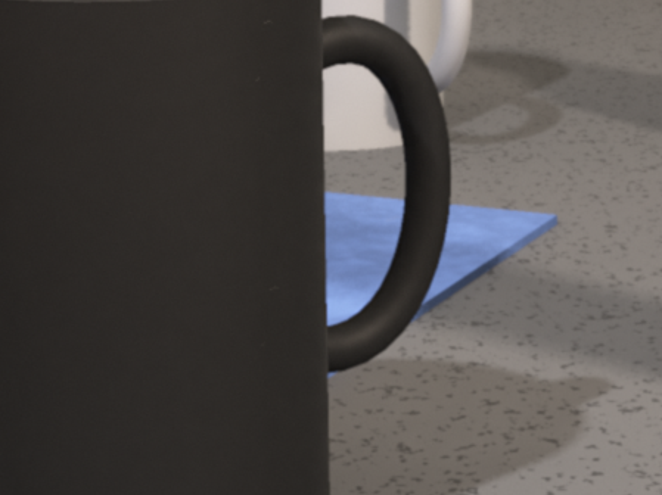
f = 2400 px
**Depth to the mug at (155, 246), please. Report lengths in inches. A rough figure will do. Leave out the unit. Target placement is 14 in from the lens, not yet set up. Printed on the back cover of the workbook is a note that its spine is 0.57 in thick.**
17

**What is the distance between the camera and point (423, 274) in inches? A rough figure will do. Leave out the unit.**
20

